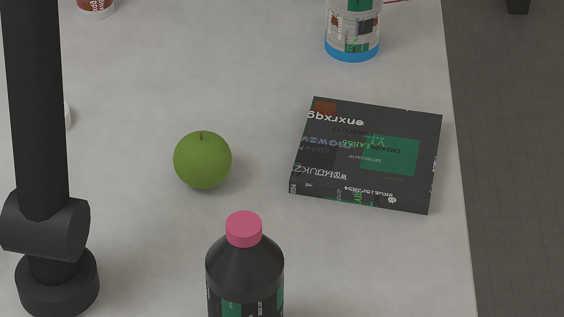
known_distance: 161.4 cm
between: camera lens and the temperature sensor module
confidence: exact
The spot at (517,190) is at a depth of 215.3 cm.
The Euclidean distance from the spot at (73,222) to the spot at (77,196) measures 18.1 cm.
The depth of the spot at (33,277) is 94.3 cm.
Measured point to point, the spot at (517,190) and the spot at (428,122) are 108.6 cm apart.
